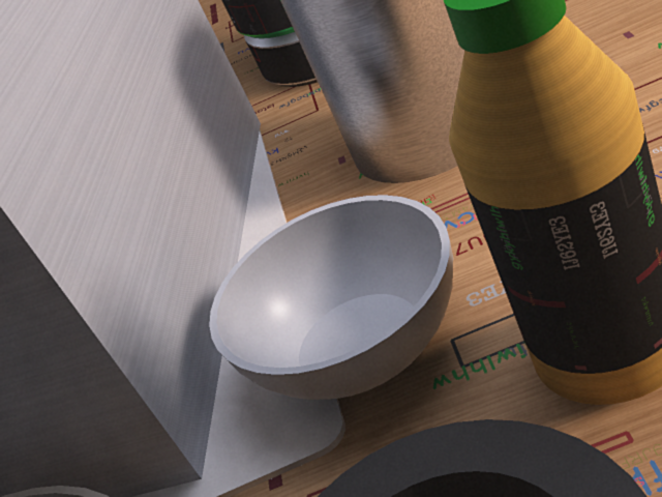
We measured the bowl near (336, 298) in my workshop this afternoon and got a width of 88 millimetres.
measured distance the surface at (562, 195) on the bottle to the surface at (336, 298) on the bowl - 148 millimetres
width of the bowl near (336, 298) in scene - 88 millimetres
